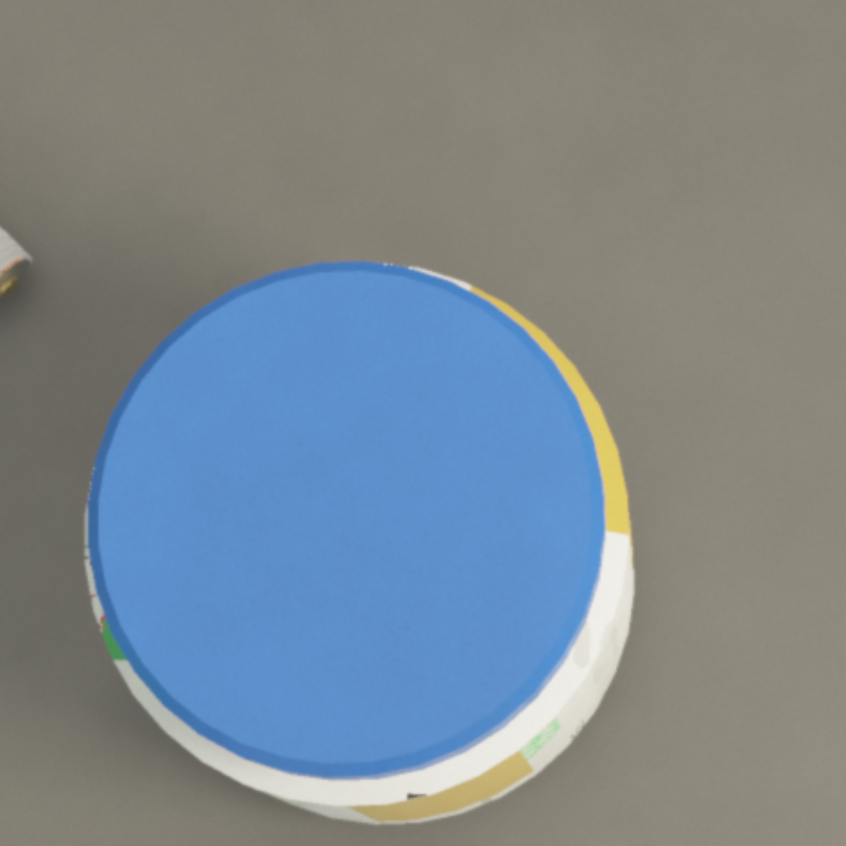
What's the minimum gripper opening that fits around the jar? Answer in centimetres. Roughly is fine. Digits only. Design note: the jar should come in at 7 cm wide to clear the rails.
9

